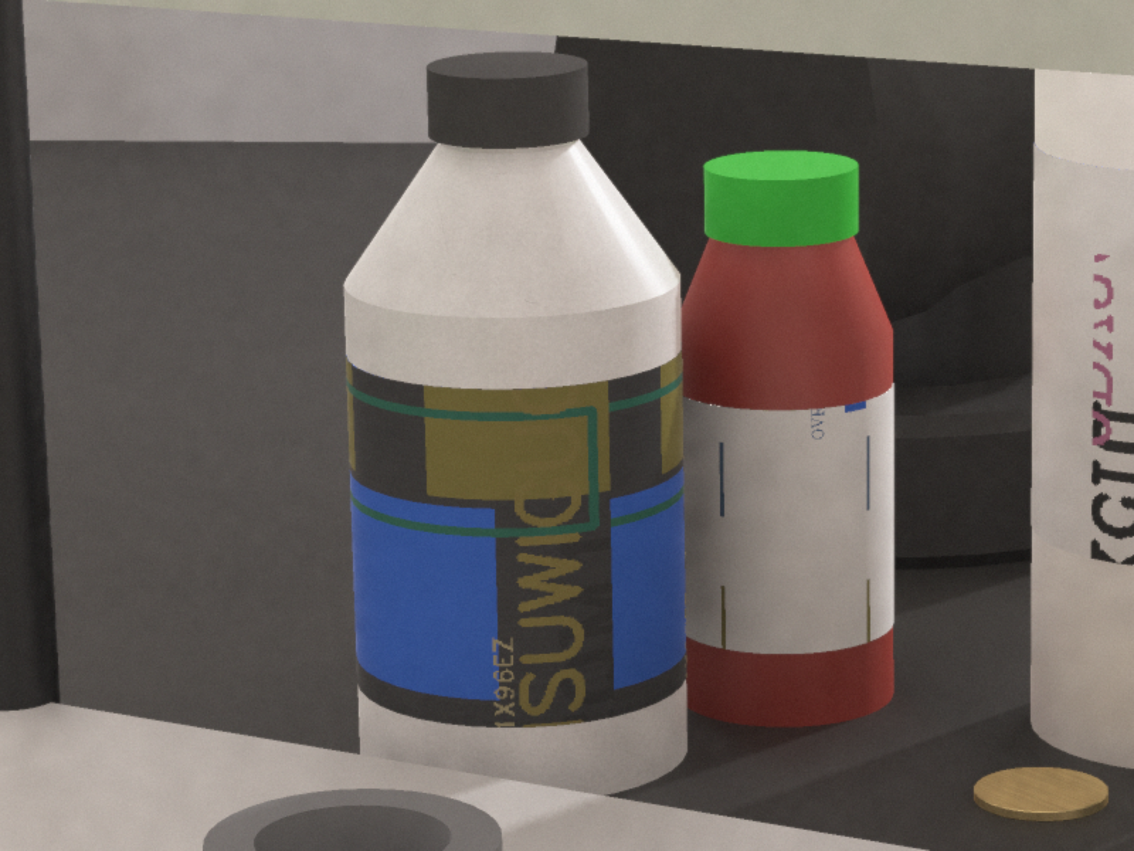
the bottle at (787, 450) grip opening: 4.1 centimeters
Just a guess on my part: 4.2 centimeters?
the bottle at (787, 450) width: 4.1 centimeters
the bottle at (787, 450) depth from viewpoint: 80.4 centimeters
